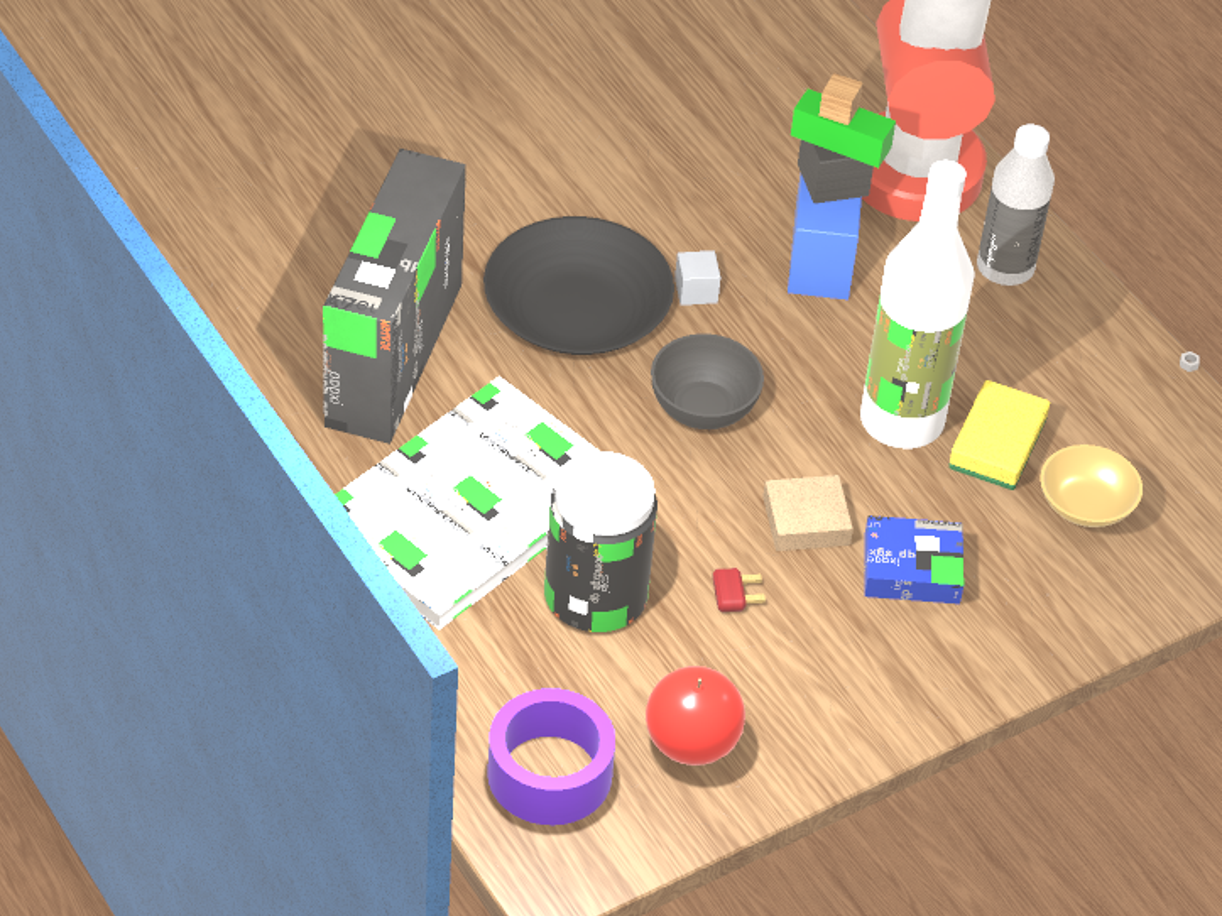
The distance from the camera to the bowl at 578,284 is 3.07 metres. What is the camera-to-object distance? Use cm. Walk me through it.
Distance from the camera = 307.0 cm (your figure)
Answer: 307.0 cm
